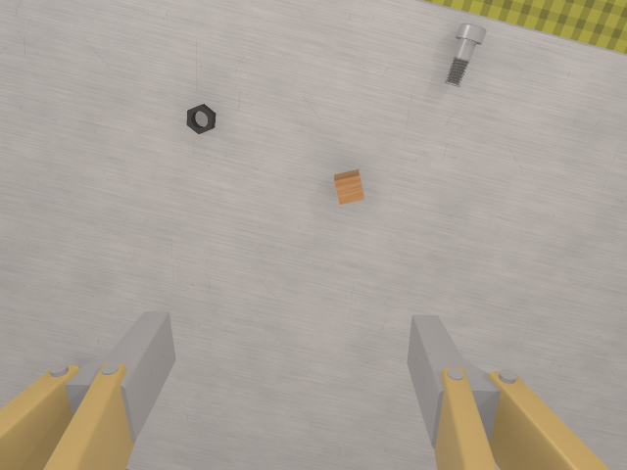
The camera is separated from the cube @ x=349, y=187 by 44 cm.
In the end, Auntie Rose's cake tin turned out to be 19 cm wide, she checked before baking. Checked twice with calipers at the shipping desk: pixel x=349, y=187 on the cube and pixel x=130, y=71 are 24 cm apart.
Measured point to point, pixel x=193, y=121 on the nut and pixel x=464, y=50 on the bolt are 26 cm apart.
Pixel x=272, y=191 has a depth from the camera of 45 cm.
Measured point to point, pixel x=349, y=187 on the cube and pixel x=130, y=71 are 24 cm apart.
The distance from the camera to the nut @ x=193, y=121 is 42 cm.
